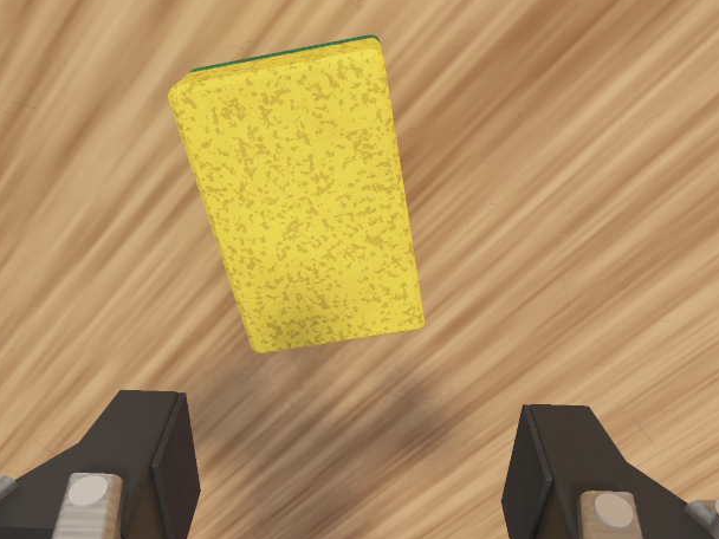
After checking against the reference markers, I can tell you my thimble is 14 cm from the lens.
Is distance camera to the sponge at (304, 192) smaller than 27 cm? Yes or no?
Yes

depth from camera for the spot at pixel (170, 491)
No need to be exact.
Around 9 cm

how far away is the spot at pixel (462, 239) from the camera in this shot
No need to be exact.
Around 24 cm

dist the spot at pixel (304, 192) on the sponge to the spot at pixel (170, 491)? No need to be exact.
Around 12 cm

